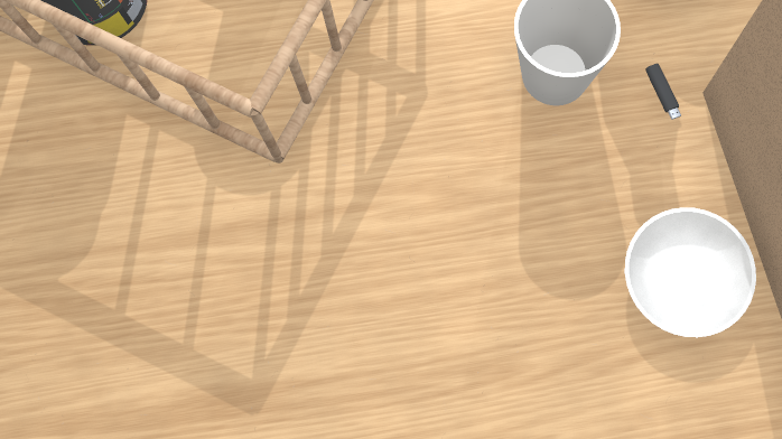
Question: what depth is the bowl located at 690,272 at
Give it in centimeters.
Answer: about 75.2 cm

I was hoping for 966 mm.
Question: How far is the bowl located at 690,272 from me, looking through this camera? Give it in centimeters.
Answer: about 75.2 cm

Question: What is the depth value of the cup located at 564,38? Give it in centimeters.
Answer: about 79.2 cm

